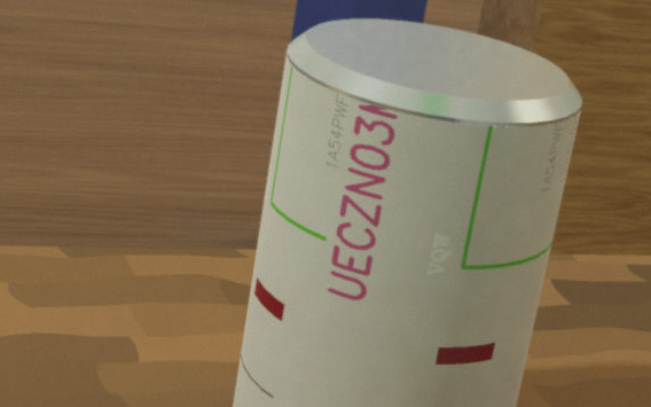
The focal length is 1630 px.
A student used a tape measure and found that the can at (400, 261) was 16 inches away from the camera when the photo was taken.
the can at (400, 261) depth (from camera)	16 inches
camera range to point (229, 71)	126 inches
